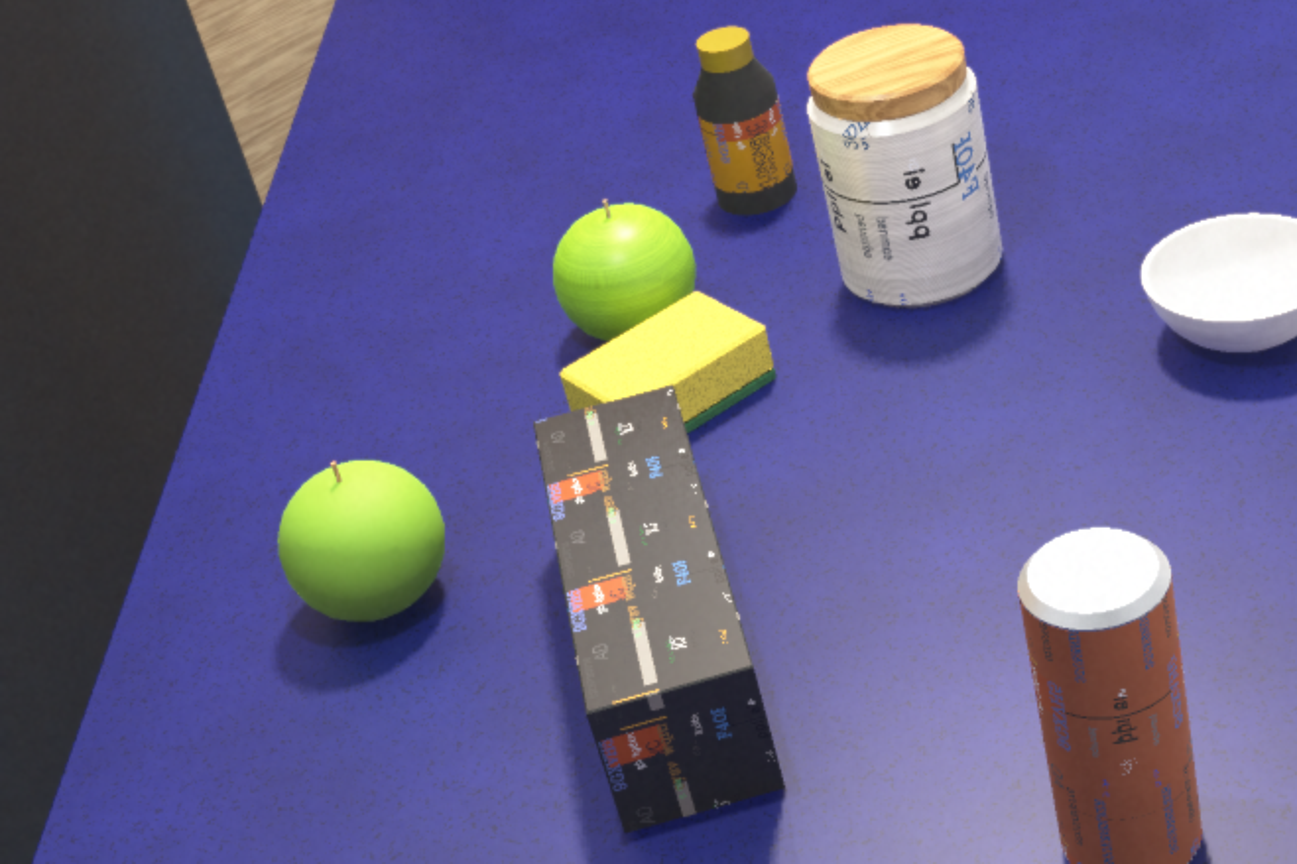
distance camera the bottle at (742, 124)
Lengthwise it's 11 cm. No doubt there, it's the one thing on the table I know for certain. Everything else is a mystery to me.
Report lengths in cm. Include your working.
Real size = 11.0 cm (your figure)
Endpoints: (720, 28), (761, 212)
Size in the image = sqrt((761 - 720)**2 + (212 - 28)**2) = 189 px
Focal length ~ 2260 px
Distance from the camera = focal length * real size / size in the image = 2260 * 11.0 / 189 = 131.5 cm
